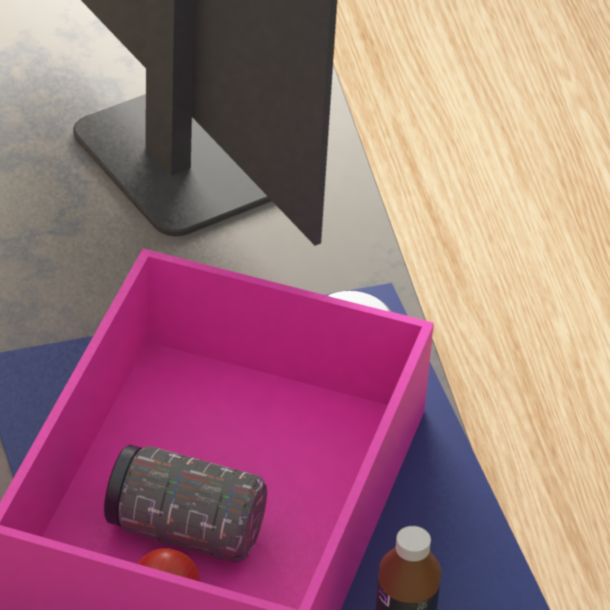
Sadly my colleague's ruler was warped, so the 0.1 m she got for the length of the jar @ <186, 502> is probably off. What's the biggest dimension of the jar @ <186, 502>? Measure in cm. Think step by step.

Depth ~ 257.8 cm
Endpoints: (108, 480), (261, 523)
Size in pixels = sqrt((261 - 108)**2 + (523 - 480)**2) = 159 px
Focal length ~ 2770 px
Real size = depth * size in pixels / focal length = 257.8 * 159 / 2770 = 14.8 cm
